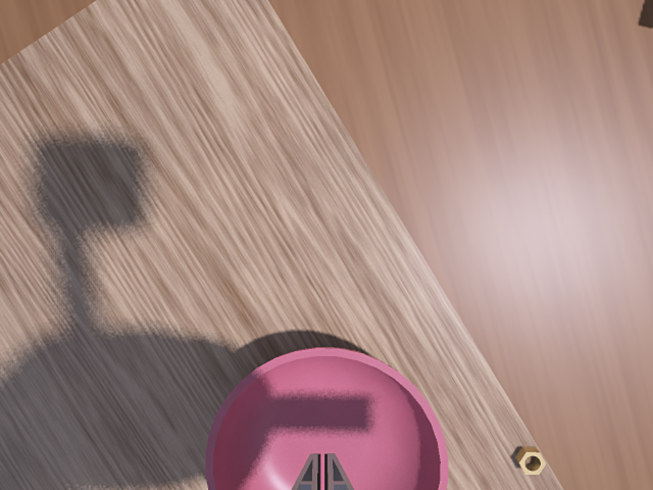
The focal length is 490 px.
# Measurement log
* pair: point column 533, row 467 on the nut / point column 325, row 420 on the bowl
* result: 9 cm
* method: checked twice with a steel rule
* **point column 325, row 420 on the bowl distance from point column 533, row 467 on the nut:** 9 cm
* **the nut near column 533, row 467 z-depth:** 20.8 cm
